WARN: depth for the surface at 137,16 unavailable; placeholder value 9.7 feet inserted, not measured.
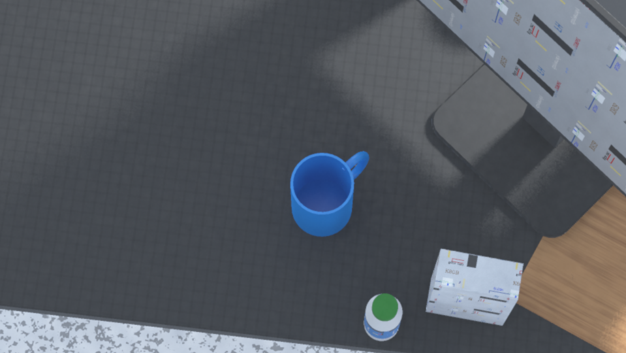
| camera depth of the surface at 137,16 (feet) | 7.1 |
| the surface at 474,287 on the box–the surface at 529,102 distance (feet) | 0.8 |
